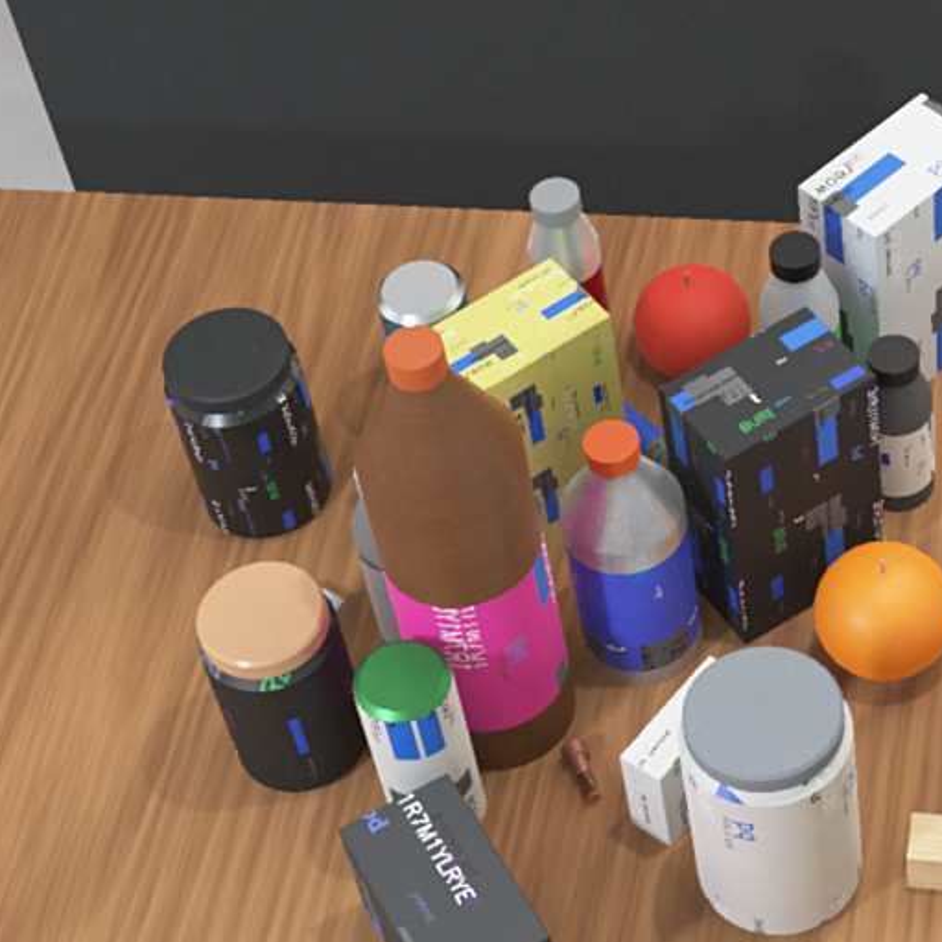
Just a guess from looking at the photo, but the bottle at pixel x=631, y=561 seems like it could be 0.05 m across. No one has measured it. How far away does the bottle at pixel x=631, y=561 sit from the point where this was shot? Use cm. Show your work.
True size ≈ 6.7 cm
Edges: (567, 563), (687, 543)
Size in pixels = sqrt((687 - 567)^2 + (563 - 543)^2) = 122 px
Focal length ≈ 2720 px
Distance = focal length * true size / size in pixels = 2720 * 6.7 / 122 = 149.4 cm
